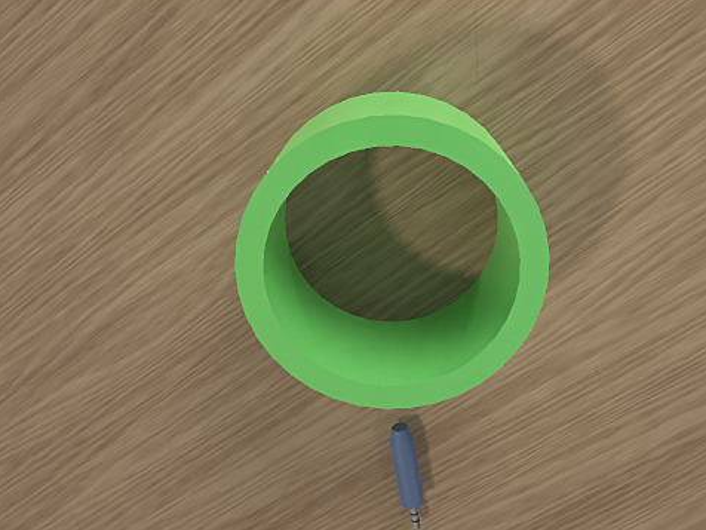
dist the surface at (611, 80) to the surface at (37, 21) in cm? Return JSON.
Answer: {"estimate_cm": 18.8}
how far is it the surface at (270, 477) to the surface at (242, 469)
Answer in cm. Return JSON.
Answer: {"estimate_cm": 1.2}
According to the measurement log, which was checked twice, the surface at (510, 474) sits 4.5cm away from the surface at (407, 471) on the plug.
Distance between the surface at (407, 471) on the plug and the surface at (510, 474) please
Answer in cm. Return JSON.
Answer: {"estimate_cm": 4.5}
